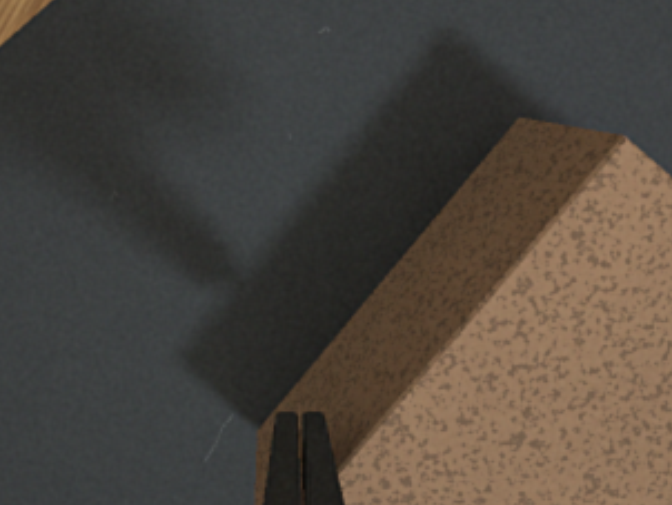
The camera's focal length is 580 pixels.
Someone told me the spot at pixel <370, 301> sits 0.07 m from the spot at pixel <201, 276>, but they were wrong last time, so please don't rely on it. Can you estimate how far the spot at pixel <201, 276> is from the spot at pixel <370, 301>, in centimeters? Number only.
5.4
